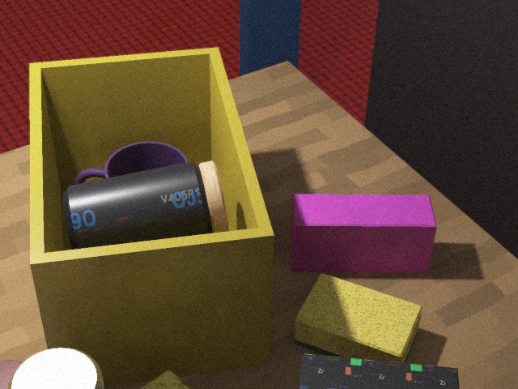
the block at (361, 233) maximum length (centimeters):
14.8
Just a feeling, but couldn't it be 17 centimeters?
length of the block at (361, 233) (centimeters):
14.8
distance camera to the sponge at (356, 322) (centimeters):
85.9
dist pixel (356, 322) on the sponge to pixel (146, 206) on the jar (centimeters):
23.1
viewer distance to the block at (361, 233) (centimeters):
92.2
